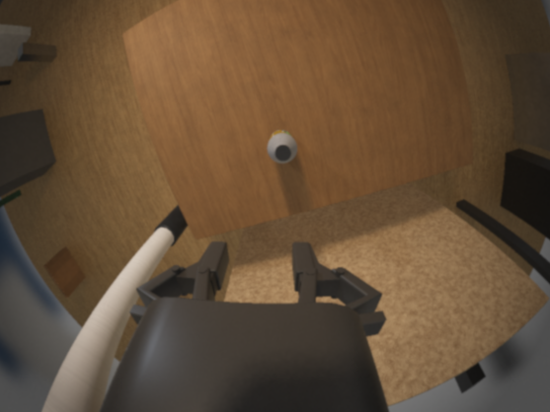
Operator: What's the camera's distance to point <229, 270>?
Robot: 1648 millimetres
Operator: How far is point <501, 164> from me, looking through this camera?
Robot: 1217 millimetres
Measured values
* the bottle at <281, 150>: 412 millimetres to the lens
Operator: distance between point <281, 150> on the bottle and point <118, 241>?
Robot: 2018 millimetres
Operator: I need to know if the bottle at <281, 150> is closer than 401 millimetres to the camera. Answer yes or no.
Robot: no
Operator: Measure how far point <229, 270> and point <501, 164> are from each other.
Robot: 2892 millimetres
